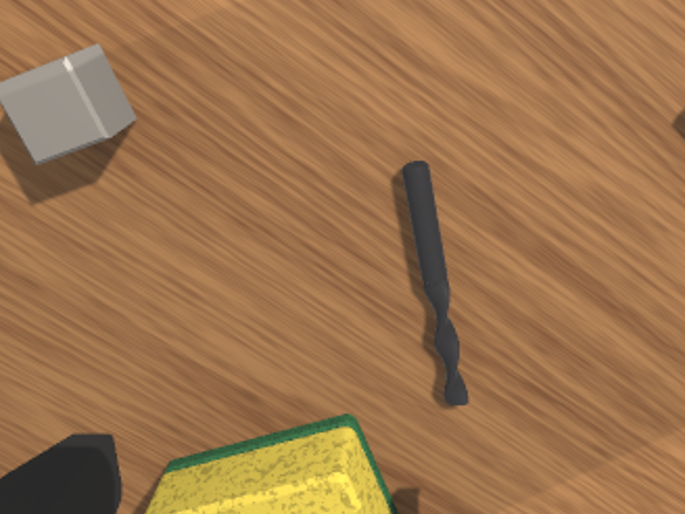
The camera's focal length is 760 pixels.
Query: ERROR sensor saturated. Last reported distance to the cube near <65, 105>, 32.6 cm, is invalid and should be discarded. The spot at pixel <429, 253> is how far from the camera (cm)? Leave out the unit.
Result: 22
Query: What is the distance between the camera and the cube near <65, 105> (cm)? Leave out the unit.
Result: 19.8
